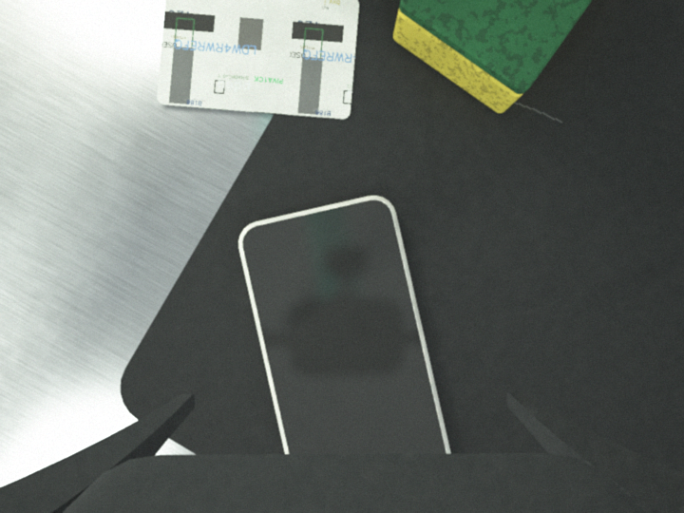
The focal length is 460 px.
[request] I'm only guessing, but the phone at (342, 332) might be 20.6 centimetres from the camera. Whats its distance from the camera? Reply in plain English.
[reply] Looks like 19.6 centimetres.
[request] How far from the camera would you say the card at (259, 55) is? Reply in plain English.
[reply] About 20.4 centimetres.
